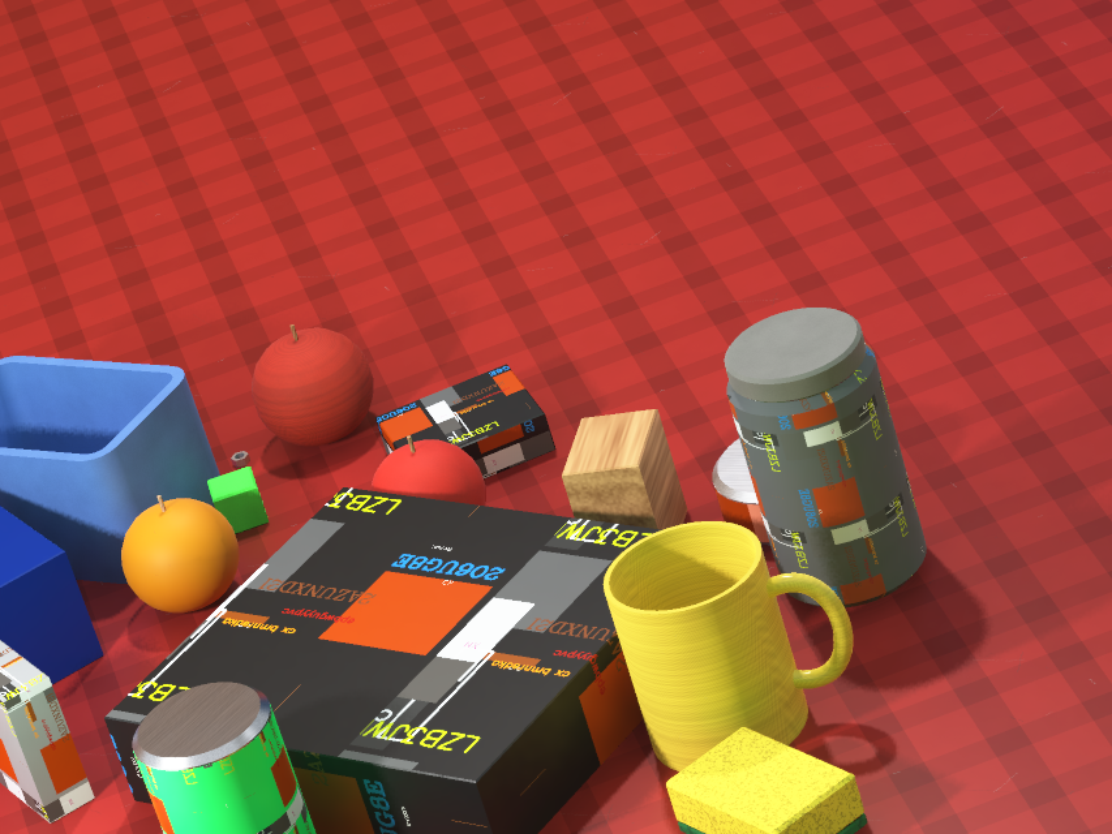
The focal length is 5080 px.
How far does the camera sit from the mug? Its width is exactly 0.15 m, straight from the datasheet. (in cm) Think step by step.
True size ~ 15.0 cm (given)
Edge pixels: (629, 667), (840, 601)
Size in pixels = sqrt((840 - 629)**2 + (667 - 601)**2) = 221 px
Distance from the camera = focal length * true size / size in pixels = 5080 * 15.0 / 221 = 344.8 cm
